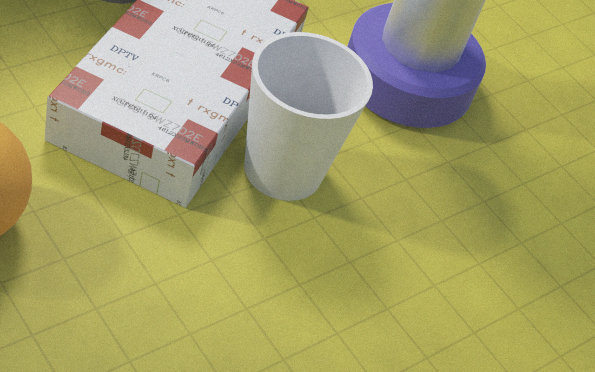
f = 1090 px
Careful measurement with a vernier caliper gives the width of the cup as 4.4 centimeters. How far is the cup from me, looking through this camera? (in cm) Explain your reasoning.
Real size ~ 4.4 cm (your figure)
Opposite edges: (248, 112), (356, 121)
Apparent size = sqrt((356 - 248)**2 + (121 - 112)**2) = 108 px
Distance = focal length * real size / apparent size = 1090 * 4.4 / 108 = 44.4 cm
